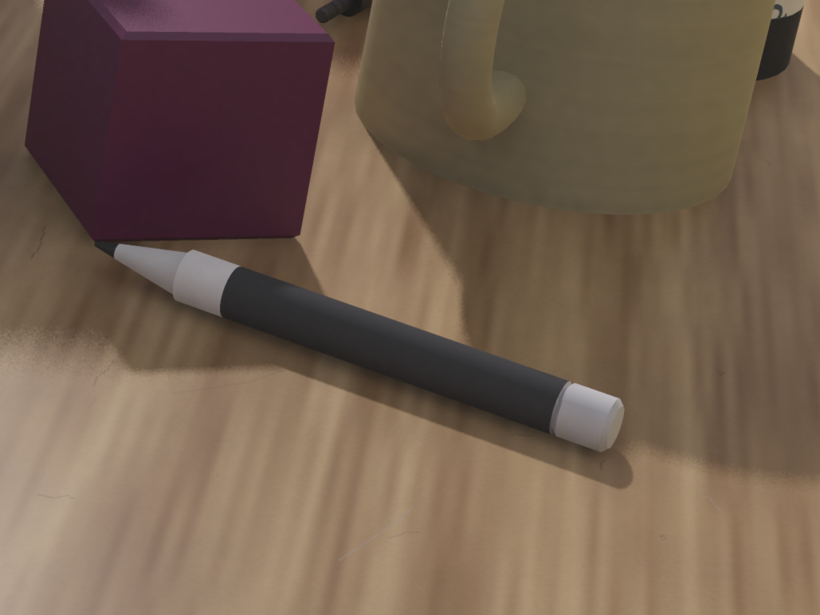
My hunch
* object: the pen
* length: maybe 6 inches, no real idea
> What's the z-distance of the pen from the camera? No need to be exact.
Approximately 19 inches.
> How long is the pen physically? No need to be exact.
Approximately 4 inches.
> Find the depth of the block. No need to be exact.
Approximately 20 inches.
